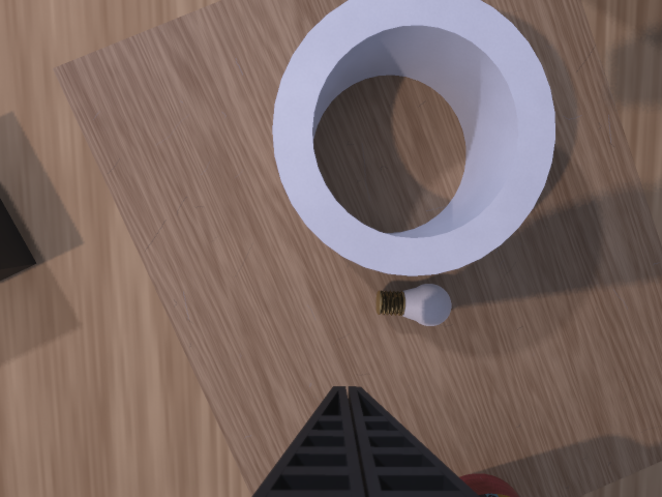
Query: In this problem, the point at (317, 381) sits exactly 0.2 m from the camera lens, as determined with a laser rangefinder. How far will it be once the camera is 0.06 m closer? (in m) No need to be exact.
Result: 0.14 m
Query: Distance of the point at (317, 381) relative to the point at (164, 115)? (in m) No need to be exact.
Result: 0.15 m
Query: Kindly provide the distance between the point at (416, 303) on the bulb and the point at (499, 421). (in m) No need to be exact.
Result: 0.09 m
